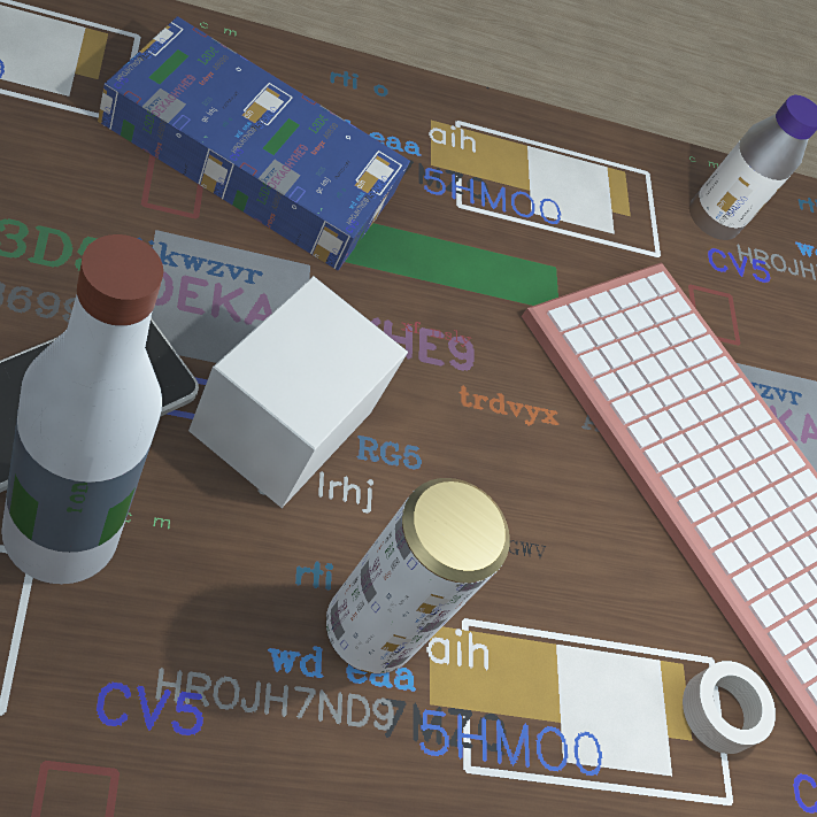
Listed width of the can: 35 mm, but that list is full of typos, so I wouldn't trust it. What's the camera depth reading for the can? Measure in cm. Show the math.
Real size: about 5.1 cm
Opposite edges: (377, 540), (454, 614)
Apparent size = sqrt((454 - 377)^2 + (614 - 540)^2) = 107 px
Focal length: about 1190 px
Depth = focal length * real size / apparent size = 1190 * 5.1 / 107 = 56.7 cm
